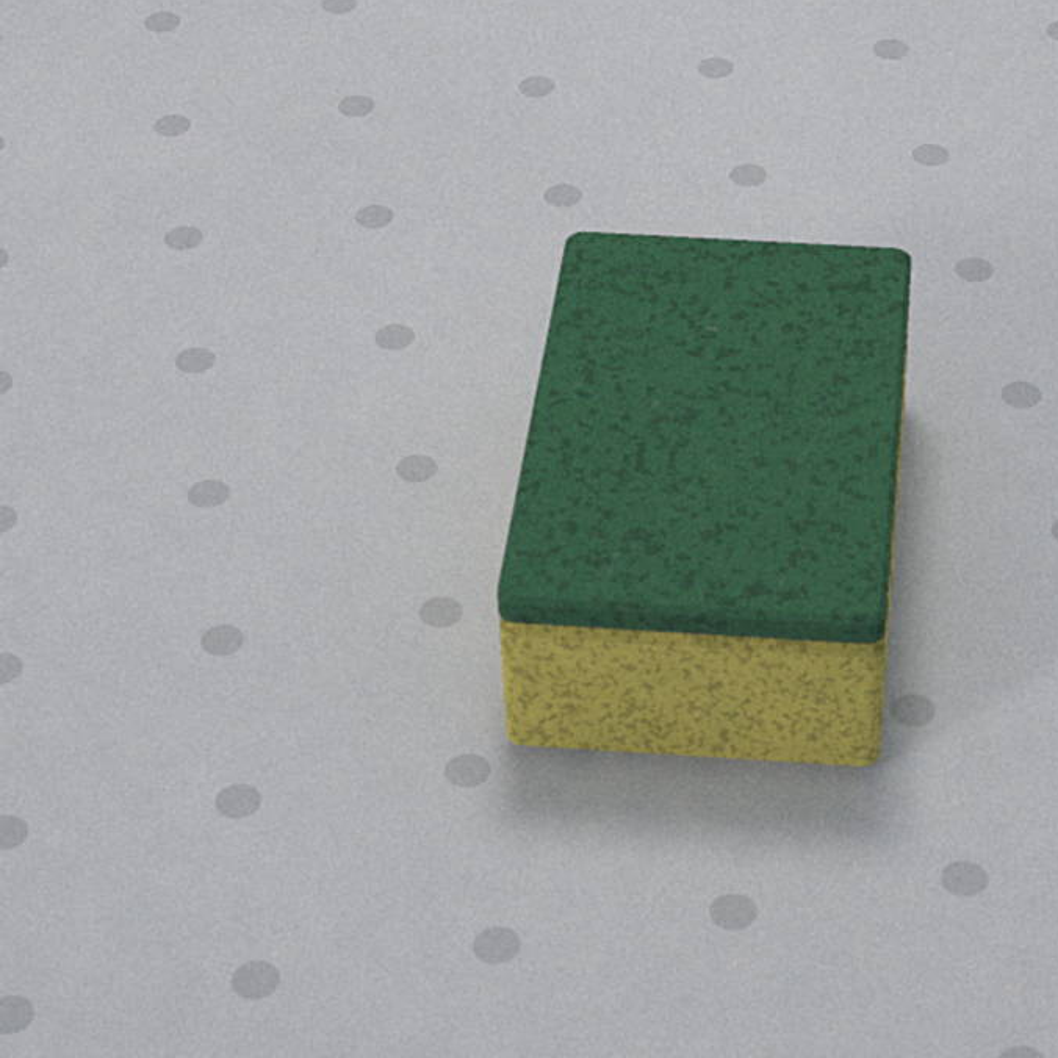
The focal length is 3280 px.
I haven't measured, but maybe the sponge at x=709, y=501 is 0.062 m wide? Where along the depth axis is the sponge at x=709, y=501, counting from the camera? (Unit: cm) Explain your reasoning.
Physical span ≈ 6.0 cm
Opposite edges: (519, 484), (897, 508)
Apparent span = √((897 − 519)² + (508 − 484)²) = 379 px
Distance = focal length × physical span ÷ apparent span = 3280 × 6.0 ÷ 379 = 51.9 cm
